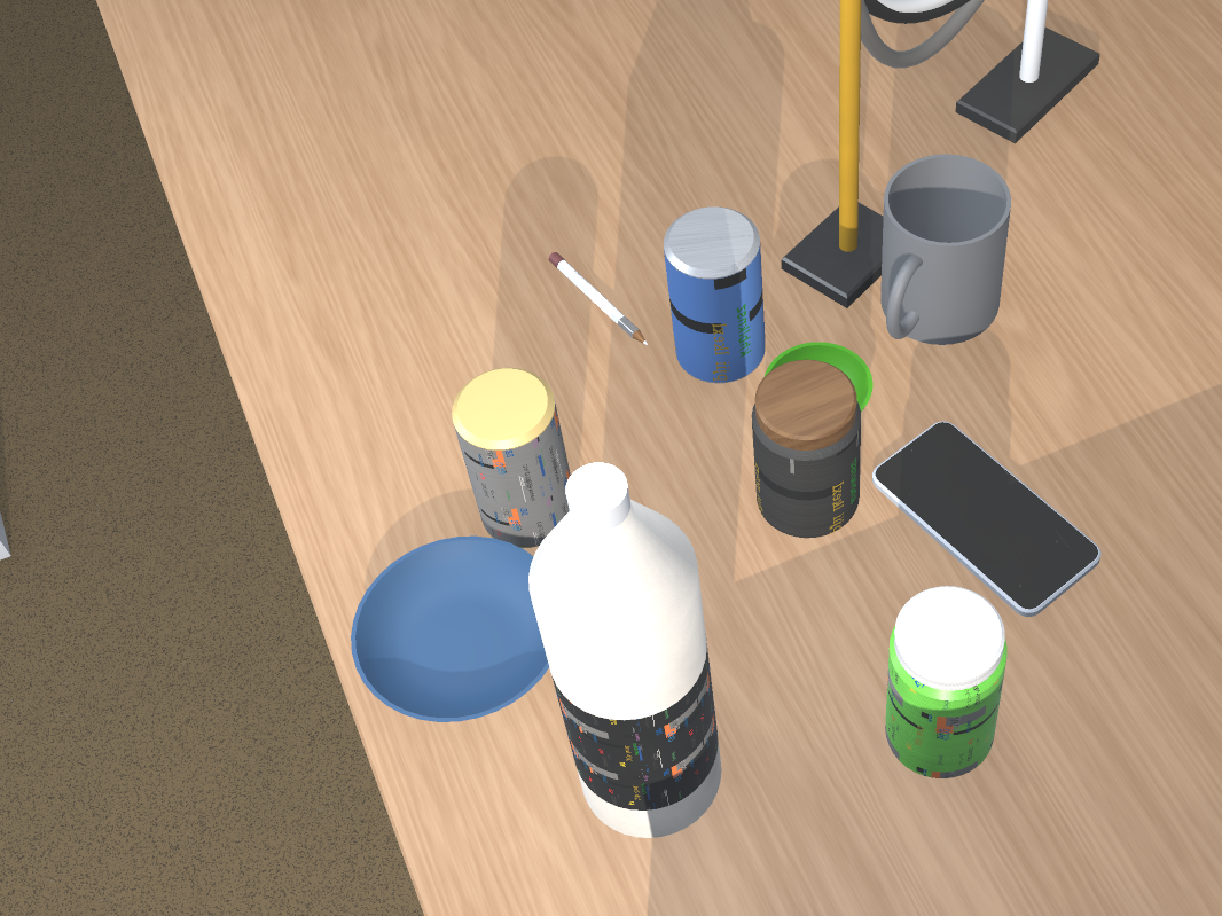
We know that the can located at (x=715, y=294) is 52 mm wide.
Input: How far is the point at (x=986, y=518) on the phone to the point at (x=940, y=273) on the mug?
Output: 145 mm
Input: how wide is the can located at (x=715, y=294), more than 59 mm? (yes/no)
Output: no
